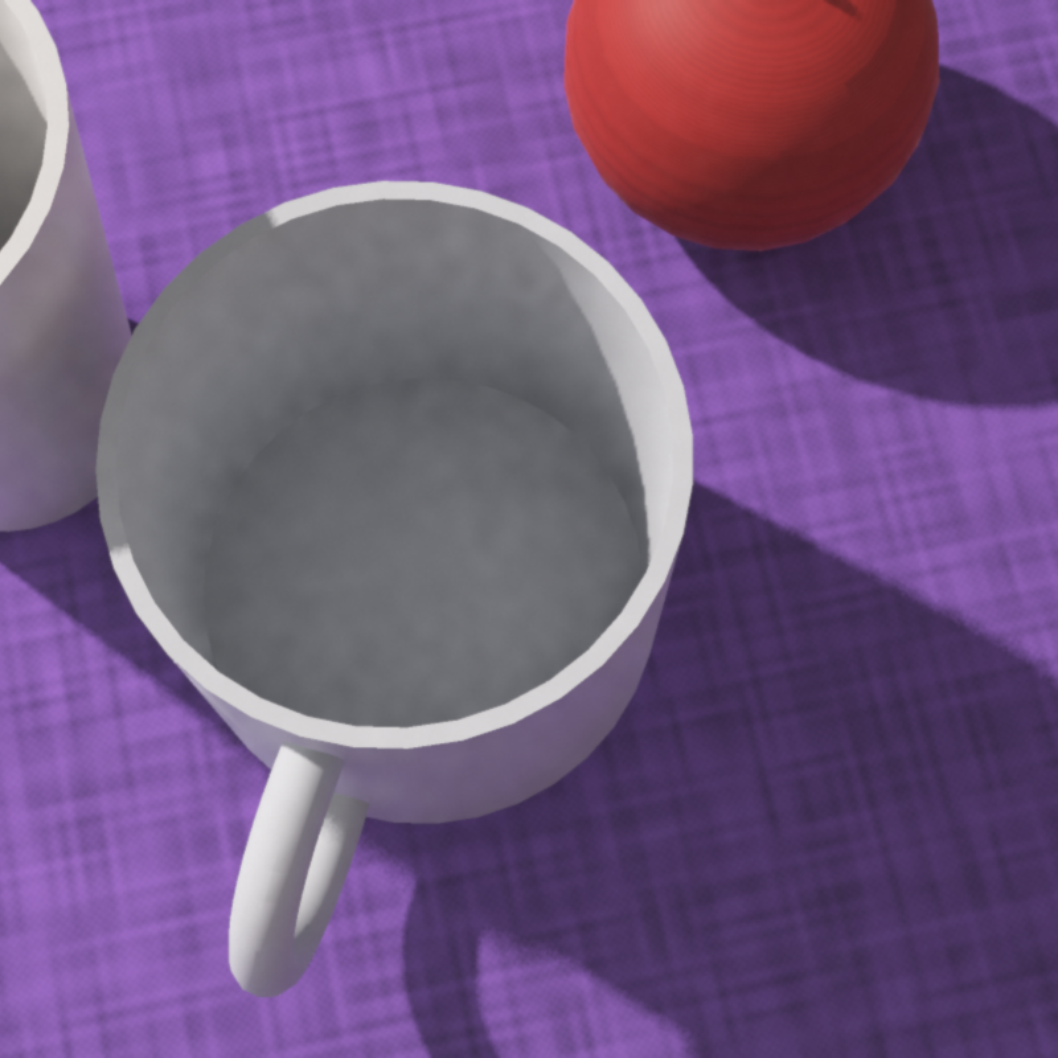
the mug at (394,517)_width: 83 mm.
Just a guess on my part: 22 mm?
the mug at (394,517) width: 83 mm.
